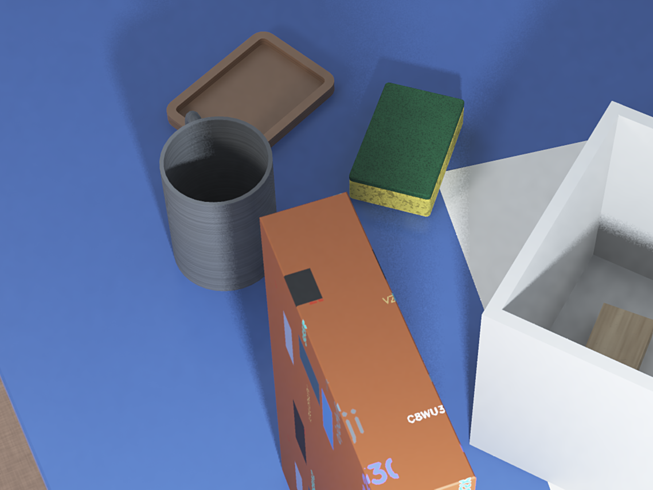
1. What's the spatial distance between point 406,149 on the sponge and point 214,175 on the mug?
Roughly 152 mm
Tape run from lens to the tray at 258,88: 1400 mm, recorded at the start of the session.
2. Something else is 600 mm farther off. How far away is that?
2000 mm
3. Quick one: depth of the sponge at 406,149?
Roughly 1328 mm
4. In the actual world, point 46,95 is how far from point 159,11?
Roughly 126 mm
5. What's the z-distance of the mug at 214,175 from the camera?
Roughly 1300 mm
